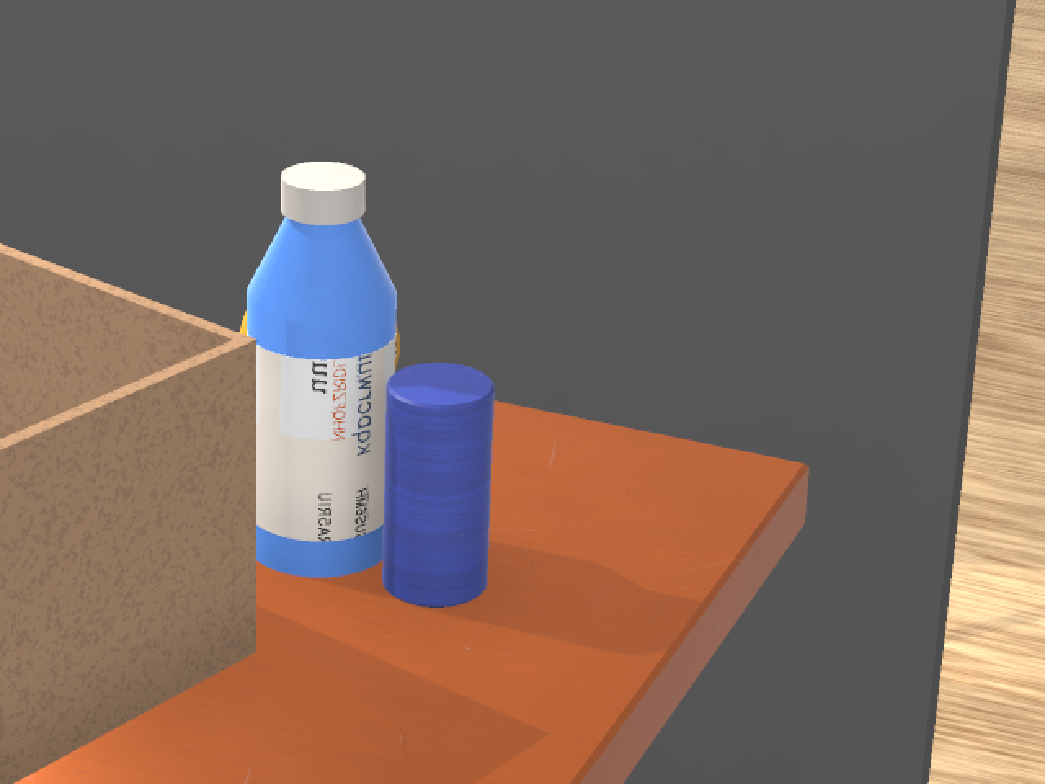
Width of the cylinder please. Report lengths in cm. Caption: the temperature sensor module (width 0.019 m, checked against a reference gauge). 3.8 cm
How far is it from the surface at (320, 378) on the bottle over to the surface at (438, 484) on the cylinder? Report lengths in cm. 5.7 cm
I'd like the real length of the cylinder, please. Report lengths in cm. 8.8 cm
